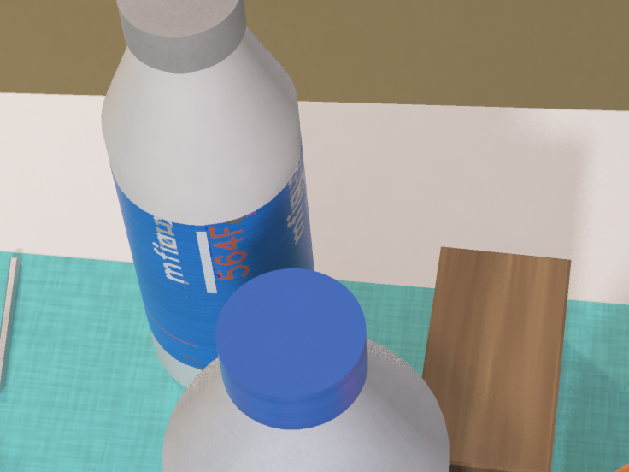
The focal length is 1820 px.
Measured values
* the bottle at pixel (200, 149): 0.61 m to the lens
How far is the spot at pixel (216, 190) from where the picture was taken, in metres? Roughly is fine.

The camera is 0.62 m from the spot at pixel (216, 190).

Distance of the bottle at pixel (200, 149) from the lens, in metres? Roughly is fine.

It's 0.61 m.

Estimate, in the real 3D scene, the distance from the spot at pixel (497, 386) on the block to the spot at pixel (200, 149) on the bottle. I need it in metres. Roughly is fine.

0.15 m

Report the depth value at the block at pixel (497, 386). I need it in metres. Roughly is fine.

The depth is 0.67 m.

